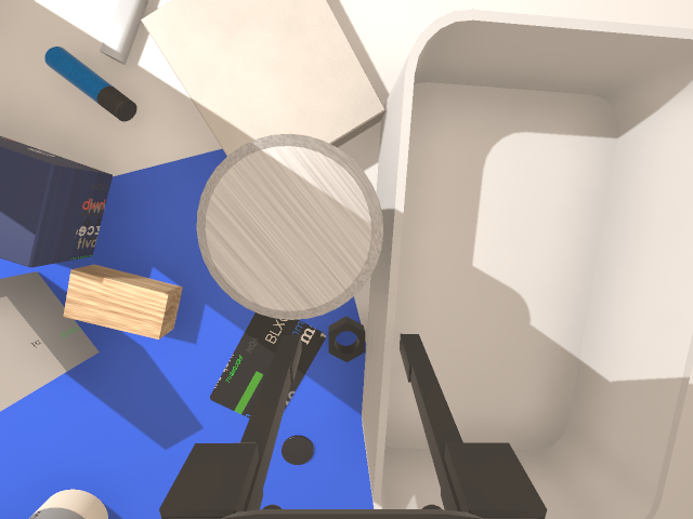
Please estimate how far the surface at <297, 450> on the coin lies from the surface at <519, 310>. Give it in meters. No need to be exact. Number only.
0.2
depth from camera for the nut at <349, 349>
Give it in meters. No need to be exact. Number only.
0.23
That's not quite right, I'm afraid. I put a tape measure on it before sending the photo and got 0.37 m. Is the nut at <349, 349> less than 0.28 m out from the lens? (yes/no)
No
